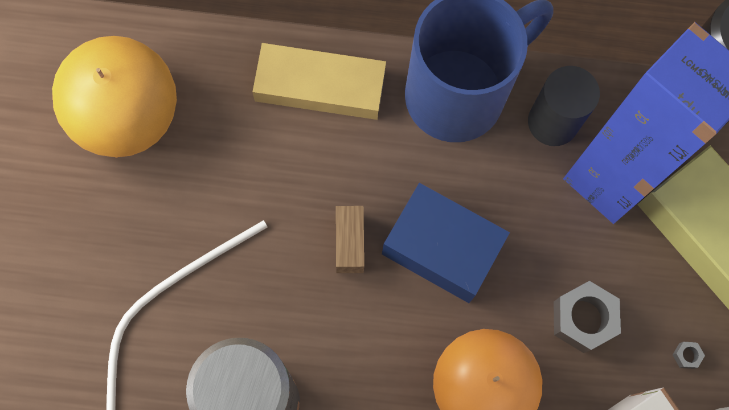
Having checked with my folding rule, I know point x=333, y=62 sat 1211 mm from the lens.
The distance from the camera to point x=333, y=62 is 1211 mm.
